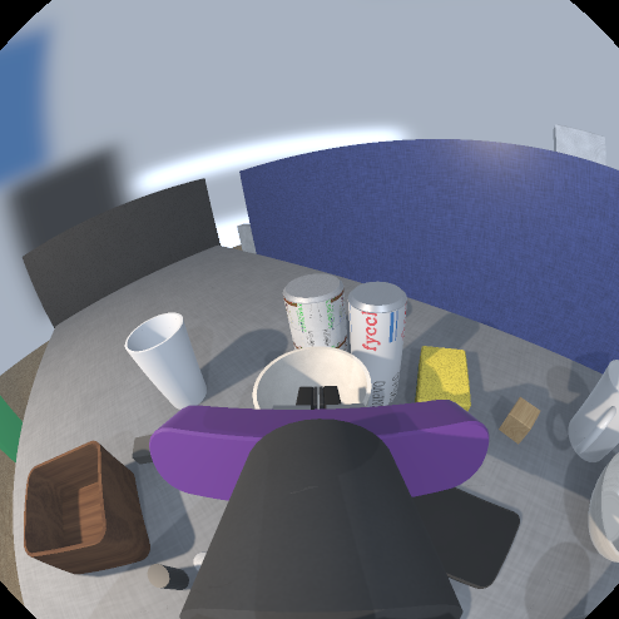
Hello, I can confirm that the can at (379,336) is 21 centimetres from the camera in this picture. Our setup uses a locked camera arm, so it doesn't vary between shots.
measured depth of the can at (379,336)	21 centimetres
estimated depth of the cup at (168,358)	24.8 centimetres
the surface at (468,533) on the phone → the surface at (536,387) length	21.5 centimetres
